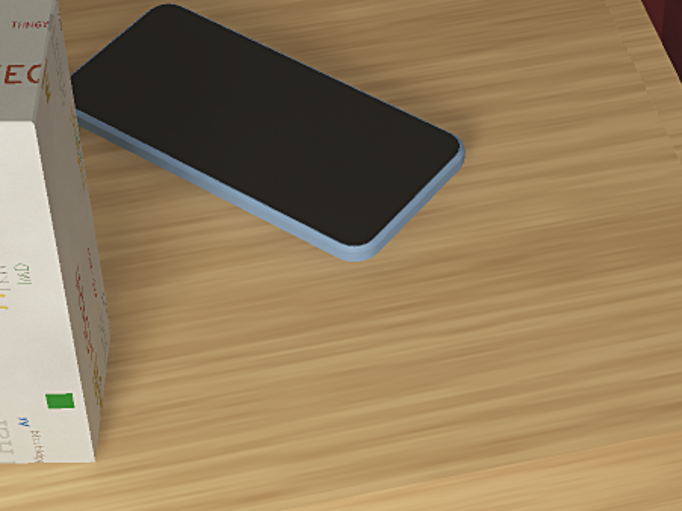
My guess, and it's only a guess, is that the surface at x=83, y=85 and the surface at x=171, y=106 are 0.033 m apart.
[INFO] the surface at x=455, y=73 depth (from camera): 0.896 m.
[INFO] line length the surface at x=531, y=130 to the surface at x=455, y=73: 0.046 m.
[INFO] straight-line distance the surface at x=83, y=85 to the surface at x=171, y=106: 0.038 m.
